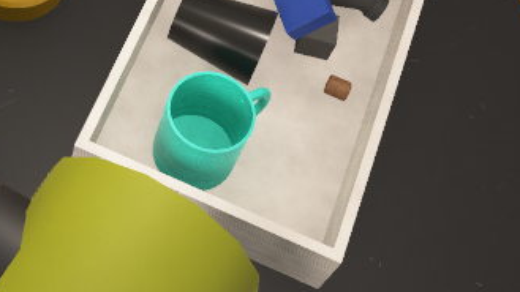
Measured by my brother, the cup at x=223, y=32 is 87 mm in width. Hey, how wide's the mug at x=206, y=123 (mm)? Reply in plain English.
80 mm

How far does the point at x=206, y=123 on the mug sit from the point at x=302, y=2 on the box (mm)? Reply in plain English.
Straight line: 147 mm.

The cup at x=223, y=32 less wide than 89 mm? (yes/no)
Yes

